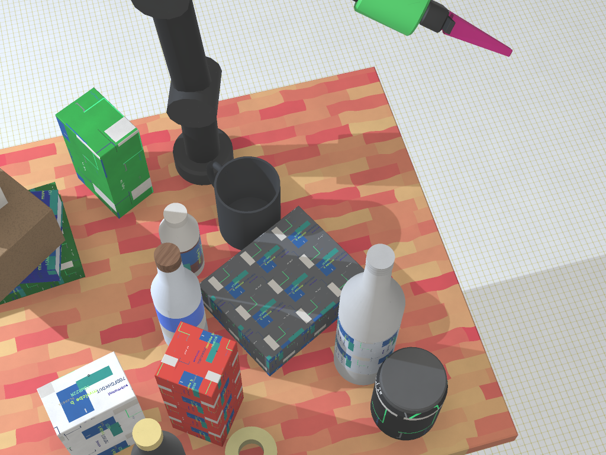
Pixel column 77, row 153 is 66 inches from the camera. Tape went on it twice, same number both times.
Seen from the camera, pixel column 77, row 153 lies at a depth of 66 inches.
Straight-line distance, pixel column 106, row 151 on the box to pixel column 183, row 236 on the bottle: 7.2 inches.
